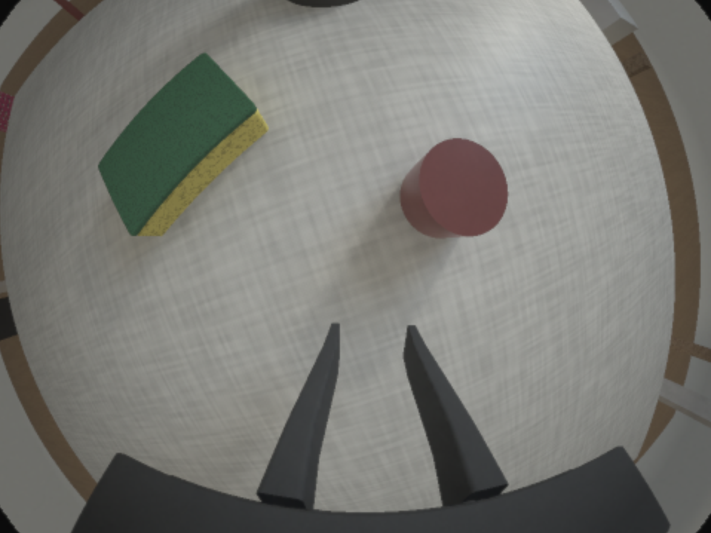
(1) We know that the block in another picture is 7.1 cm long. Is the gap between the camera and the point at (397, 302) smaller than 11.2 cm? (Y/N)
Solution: N
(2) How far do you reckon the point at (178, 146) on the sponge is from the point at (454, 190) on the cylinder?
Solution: 16.2 cm
